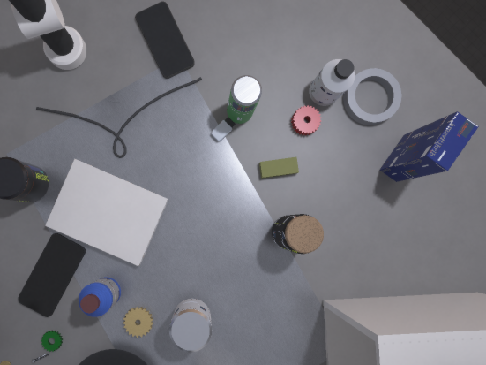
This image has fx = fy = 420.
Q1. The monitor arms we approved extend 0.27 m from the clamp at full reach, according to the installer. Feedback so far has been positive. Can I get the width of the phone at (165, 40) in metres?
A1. 0.069 m

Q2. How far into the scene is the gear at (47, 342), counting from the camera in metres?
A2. 0.818 m

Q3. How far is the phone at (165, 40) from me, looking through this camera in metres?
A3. 0.832 m

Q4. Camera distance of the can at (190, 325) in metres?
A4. 0.716 m

